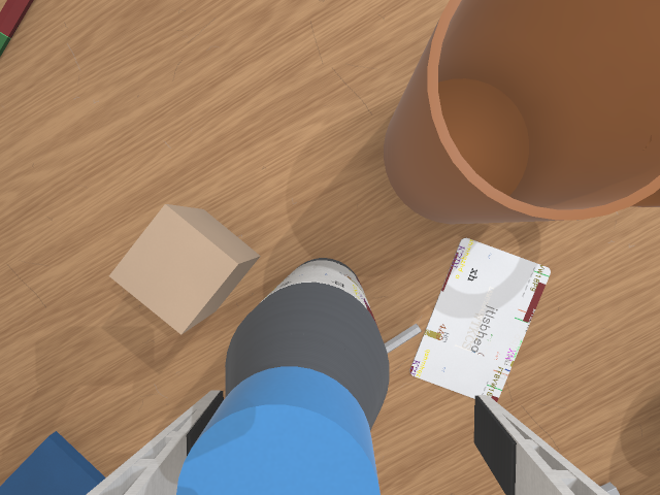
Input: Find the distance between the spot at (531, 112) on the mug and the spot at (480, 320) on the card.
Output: Roughly 11 centimetres.
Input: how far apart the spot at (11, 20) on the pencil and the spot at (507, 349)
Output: Approximately 33 centimetres.
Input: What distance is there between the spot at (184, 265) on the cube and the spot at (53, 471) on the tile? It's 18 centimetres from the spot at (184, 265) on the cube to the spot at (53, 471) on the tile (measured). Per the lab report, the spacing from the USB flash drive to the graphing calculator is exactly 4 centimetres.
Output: Straight line: 18 centimetres.
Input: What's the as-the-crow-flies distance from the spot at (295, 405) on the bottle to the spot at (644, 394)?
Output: I get 26 centimetres.
